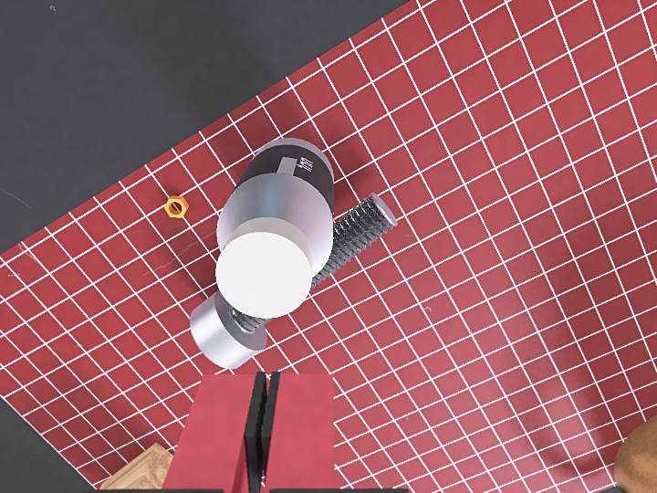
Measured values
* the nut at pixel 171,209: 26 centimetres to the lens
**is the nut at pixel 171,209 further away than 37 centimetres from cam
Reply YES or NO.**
NO

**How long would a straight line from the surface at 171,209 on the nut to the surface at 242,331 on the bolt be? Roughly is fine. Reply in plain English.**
The segment joining the surface at 171,209 on the nut and the surface at 242,331 on the bolt has a length of 7 centimetres.

